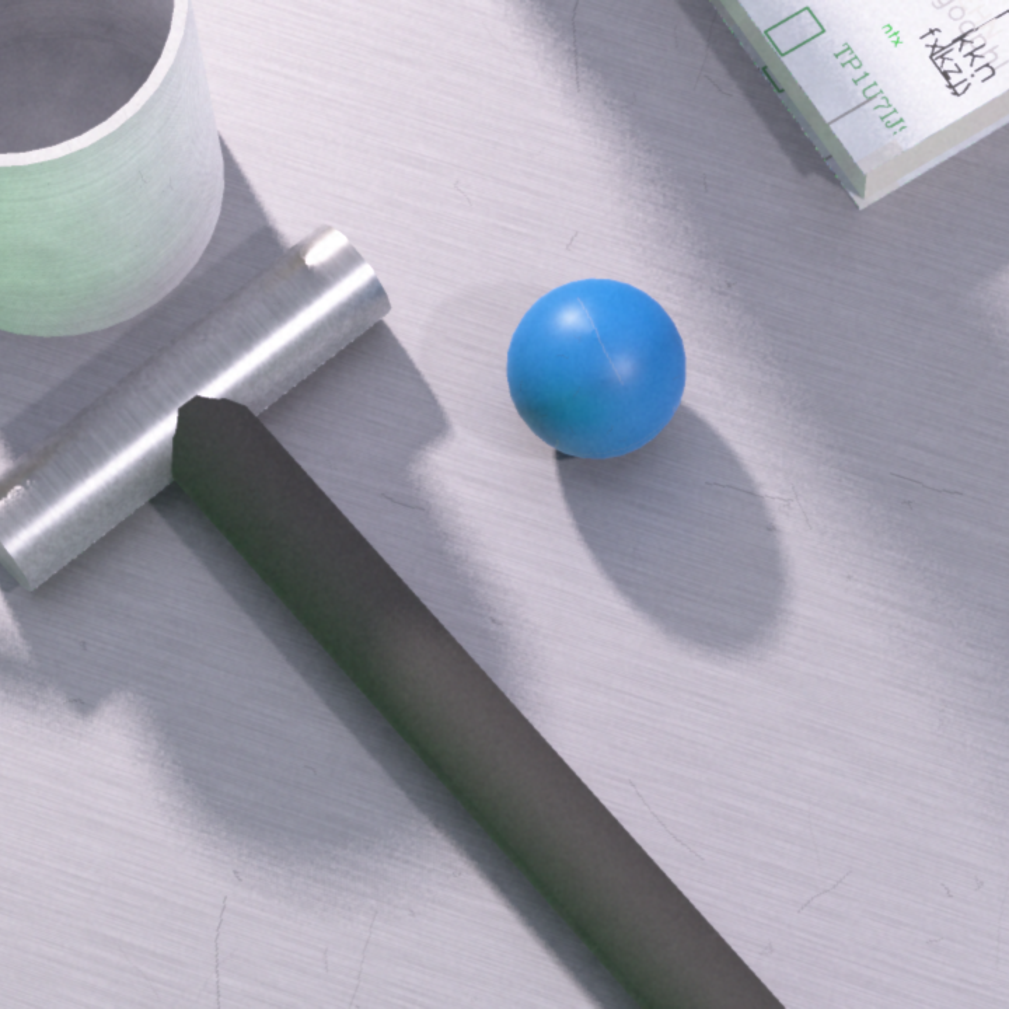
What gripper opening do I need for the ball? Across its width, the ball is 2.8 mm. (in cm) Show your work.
2.8 mm can't be right, so I'll go by the picture.
Distance from the camera ≈ 108.7 cm
Edges: (508, 362), (684, 374)
Size in pixels = √((684 − 508)² + (374 − 362)²) = 176 px
Focal length ≈ 4630 px
Real size = distance from the camera × size in pixels / focal length = 108.7 × 176 / 4630 = 4.1 cm
